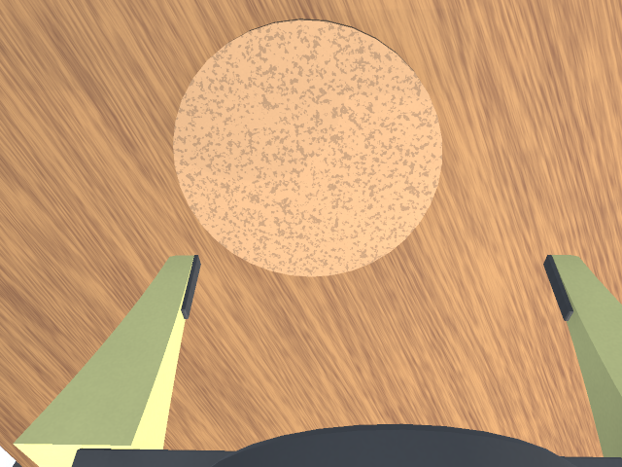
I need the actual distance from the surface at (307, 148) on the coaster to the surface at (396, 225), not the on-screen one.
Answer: ~4.7 cm
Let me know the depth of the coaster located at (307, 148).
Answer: ~19 cm
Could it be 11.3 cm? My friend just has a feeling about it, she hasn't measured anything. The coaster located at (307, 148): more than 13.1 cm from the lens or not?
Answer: Yes
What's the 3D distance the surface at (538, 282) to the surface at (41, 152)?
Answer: ~21 cm
